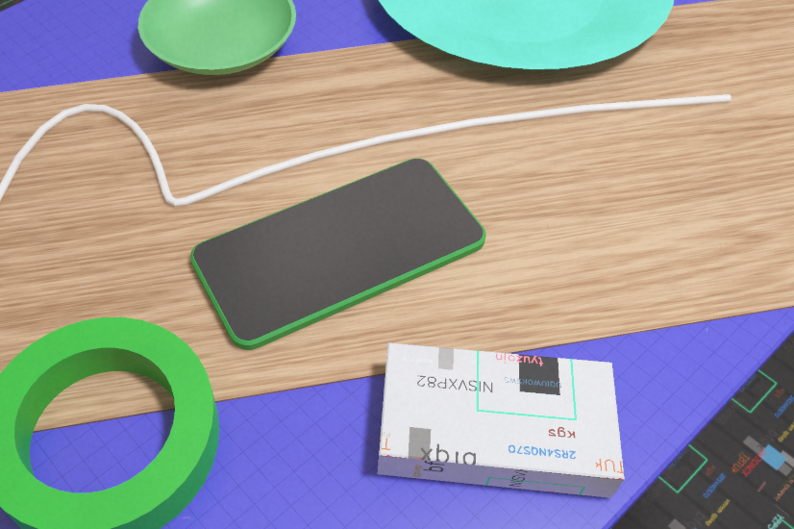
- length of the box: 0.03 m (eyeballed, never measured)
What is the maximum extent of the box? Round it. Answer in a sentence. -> I make the box about 0.11 m.
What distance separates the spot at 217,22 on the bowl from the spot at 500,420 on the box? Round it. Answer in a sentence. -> I'd say 0.37 m.
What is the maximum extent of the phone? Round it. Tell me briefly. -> 0.16 m end to end.
